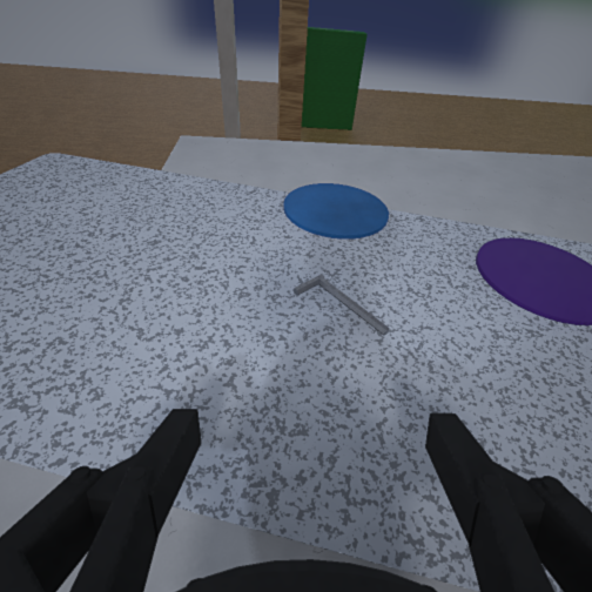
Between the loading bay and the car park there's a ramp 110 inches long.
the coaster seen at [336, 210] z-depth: 12 inches
